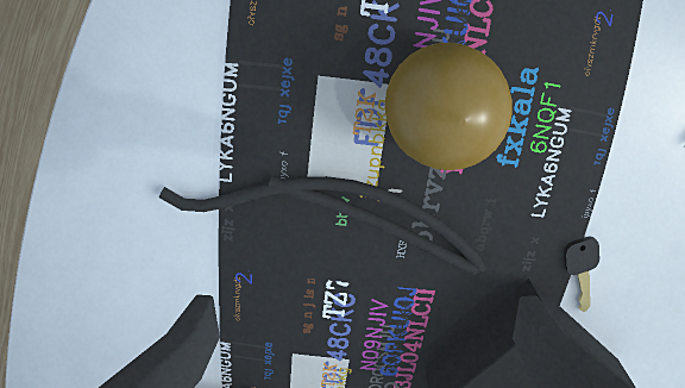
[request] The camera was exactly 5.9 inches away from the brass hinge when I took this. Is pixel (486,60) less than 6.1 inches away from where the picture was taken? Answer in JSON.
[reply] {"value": false}
